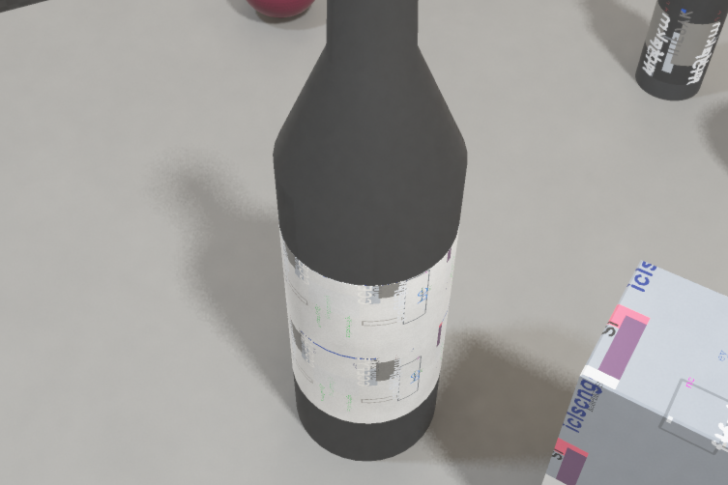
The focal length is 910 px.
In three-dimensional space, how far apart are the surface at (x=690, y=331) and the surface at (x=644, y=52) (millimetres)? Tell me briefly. Roughly 366 millimeters.
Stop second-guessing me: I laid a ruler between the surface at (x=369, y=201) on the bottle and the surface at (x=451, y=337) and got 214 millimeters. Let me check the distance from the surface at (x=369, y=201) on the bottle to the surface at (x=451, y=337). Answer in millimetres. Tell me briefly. Straight line: 214 millimeters.
